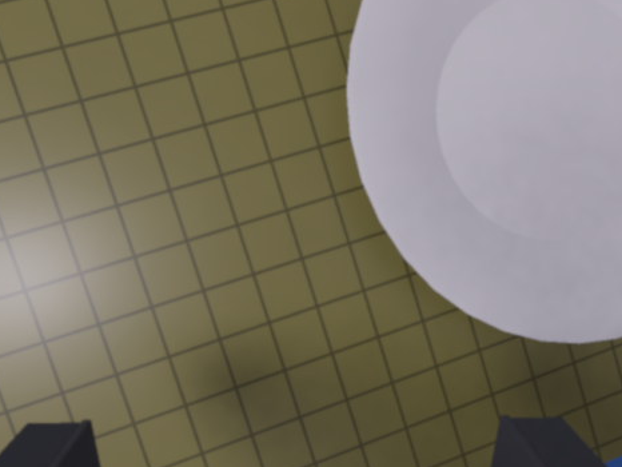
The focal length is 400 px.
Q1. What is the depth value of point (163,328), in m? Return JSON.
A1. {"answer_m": 0.144}

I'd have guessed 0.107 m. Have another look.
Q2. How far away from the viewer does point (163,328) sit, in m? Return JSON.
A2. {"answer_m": 0.144}

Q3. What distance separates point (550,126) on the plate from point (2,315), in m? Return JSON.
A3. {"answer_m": 0.22}

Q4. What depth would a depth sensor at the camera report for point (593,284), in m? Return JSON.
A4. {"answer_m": 0.157}

